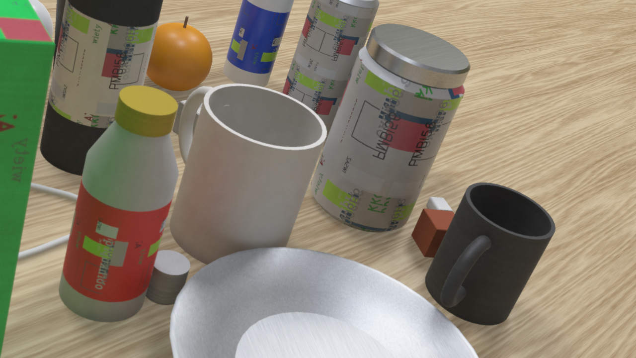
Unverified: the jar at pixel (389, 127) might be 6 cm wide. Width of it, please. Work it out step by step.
Distance ≈ 62.4 cm
Endpoints: (338, 107), (438, 151)
Apparent size = √((438 - 338)² + (151 - 107)²) = 109 px
Focal length ≈ 860 px
Actual size = distance × apparent size / focal length = 62.4 × 109 / 860 = 7.9 cm
